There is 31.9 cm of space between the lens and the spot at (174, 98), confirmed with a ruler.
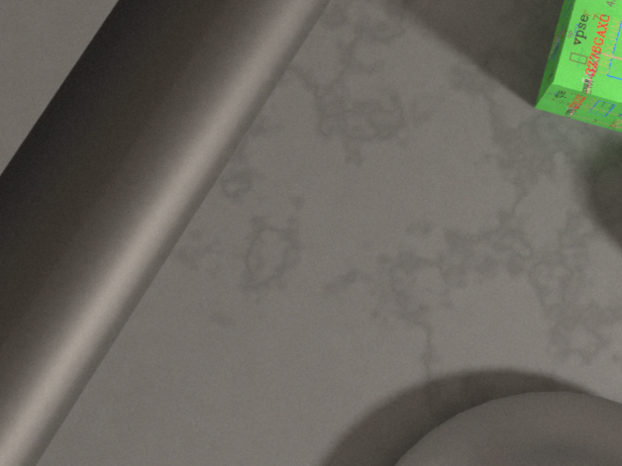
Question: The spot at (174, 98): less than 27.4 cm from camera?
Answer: no

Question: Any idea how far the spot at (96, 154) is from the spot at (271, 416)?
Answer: about 50 cm

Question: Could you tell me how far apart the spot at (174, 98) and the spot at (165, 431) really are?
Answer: about 49.7 cm

